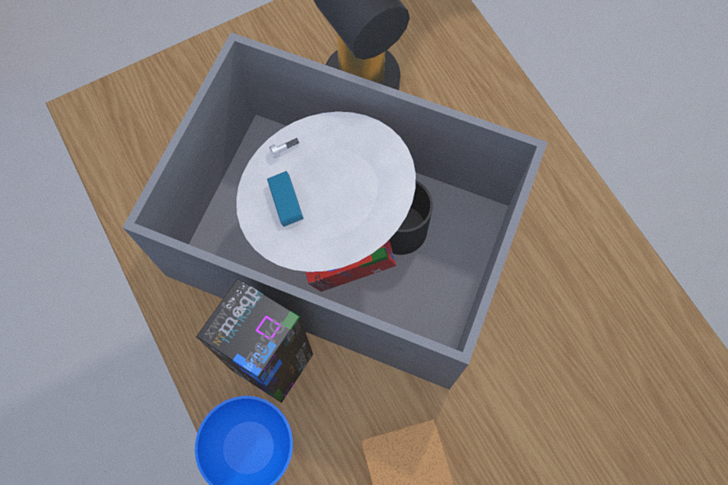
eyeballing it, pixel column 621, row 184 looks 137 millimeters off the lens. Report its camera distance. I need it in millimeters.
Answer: approximately 1875 millimeters
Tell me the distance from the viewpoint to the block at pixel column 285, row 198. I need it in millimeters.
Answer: approximately 790 millimeters
